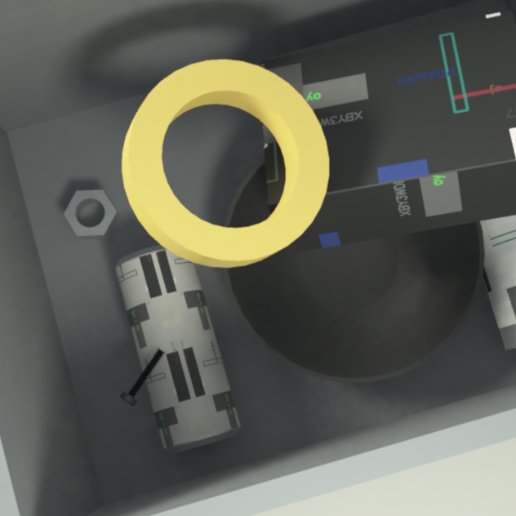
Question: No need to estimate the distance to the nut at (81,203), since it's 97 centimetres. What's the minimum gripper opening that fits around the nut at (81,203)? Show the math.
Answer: Distance from the camera ≈ 97.0 cm (from the question)
Edge pixels: (71, 227), (111, 202)
Apparent size = √((111 − 71)² + (227 − 202)²) = 47 px
Focal length ≈ 1030 px
Actual size = distance from the camera × apparent size / focal length = 97.0 × 47 / 1030 = 4.4 cm
